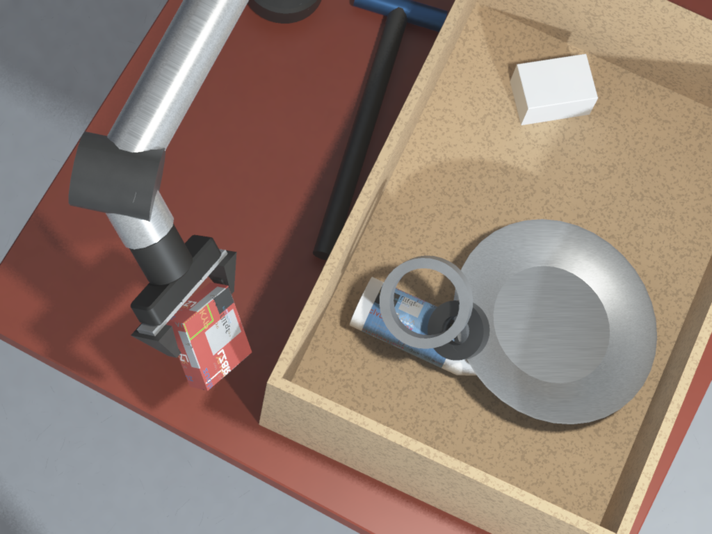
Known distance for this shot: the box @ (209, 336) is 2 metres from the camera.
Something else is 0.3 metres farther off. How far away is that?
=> 2.3 metres.
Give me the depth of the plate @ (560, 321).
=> 2.17 metres.
